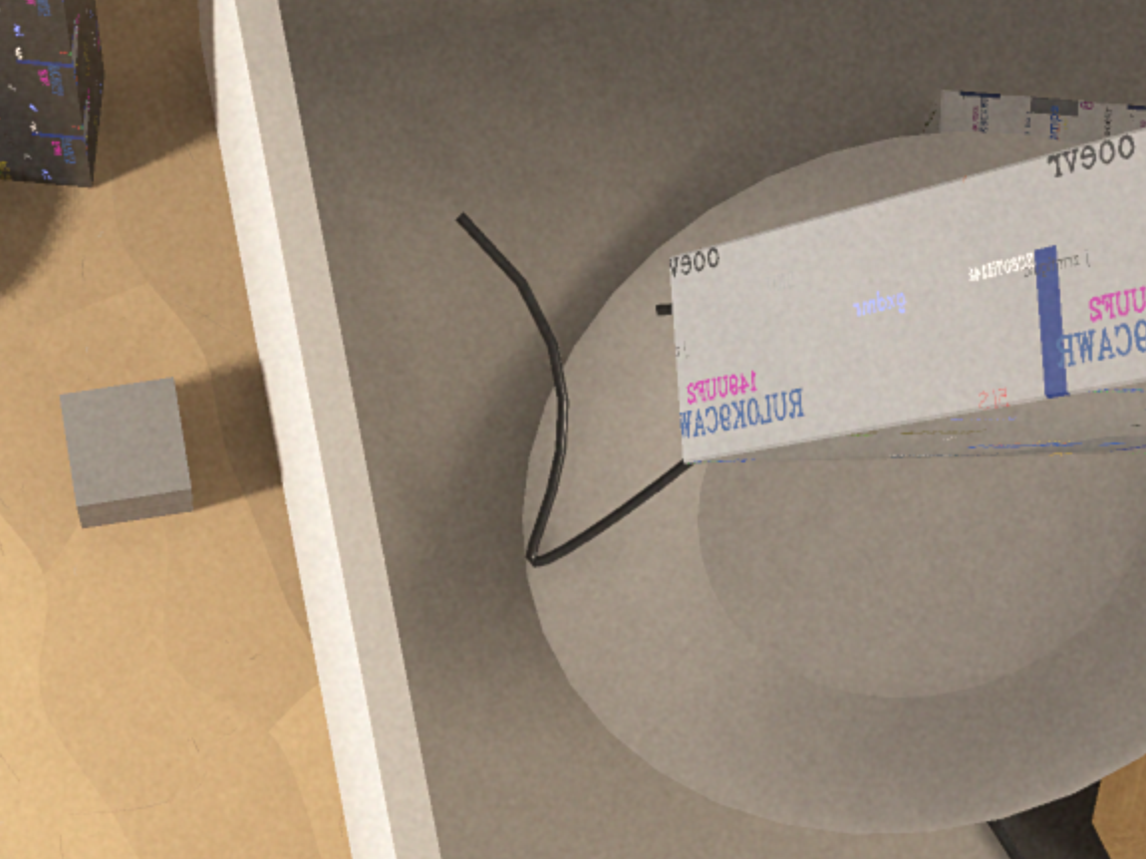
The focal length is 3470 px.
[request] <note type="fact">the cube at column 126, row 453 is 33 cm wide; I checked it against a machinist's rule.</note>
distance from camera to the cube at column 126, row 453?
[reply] Roughly 1029 mm from the viewpoint.
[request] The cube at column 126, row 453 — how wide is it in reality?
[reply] Roughly 33 mm. The 33 cm figure must have the wrong number or unit.
